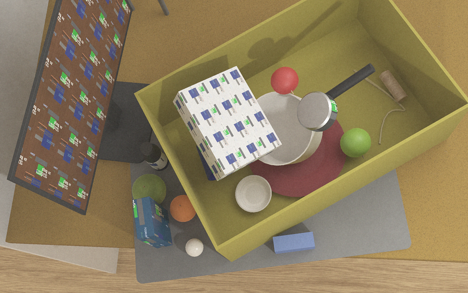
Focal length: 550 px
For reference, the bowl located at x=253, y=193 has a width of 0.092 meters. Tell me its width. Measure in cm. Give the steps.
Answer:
Actual span: about 9.2 cm (given)
So the width is 9.2 cm.
